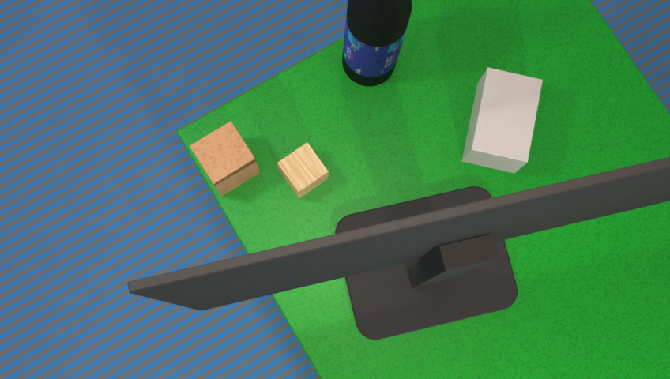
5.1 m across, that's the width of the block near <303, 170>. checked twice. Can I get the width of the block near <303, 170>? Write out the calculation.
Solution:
5.1 m can't be right, so I'll go by the picture.
Distance from the camera ≈ 101.5 cm
Opposite edges: (287, 181), (319, 159)
Size in the image = sqrt((319 - 287)^2 + (181 - 159)^2) = 39 px
Focal length ≈ 780 px
Physical size = distance from the camera * size in the image / focal length = 101.5 * 39 / 780 = 5.1 cm
